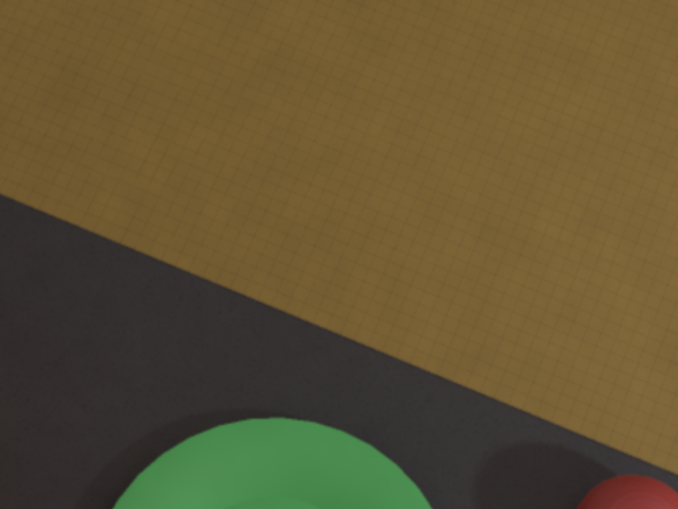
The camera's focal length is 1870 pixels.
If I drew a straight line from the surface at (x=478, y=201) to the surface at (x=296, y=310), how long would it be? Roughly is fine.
24 cm
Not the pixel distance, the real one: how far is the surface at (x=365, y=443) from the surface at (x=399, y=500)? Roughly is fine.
4 cm
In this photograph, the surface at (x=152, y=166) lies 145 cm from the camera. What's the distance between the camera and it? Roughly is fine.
145 cm
